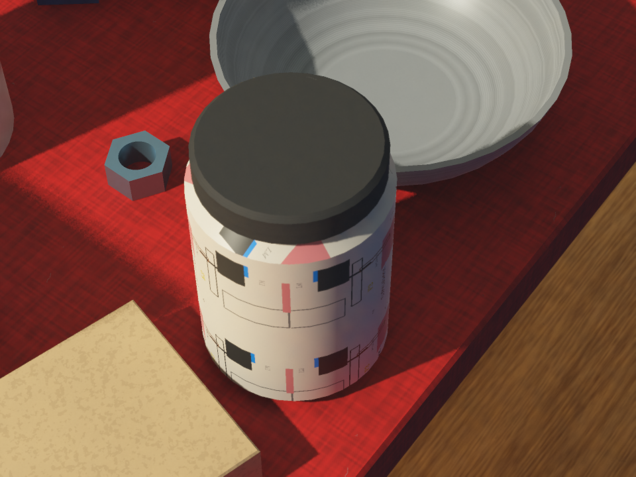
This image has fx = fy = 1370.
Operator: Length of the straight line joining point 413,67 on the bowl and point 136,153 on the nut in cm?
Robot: 13.6 centimetres
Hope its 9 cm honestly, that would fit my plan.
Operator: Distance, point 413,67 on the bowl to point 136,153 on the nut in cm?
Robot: 13.6 centimetres
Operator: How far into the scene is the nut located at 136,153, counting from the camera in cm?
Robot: 60.7 centimetres
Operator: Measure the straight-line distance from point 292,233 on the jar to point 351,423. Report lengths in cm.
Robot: 11 centimetres
